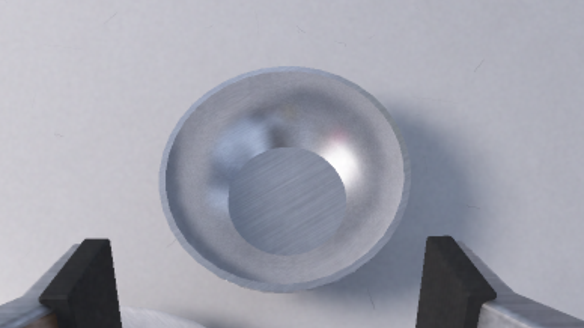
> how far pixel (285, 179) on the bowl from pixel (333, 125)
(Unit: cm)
Approximately 3.8 centimeters.
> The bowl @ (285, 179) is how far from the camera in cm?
About 25.3 centimeters.
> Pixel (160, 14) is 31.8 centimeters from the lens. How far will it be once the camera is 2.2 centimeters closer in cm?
It works out to 29.6 centimeters.
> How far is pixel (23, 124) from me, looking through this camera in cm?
Depth: 28.2 centimeters.
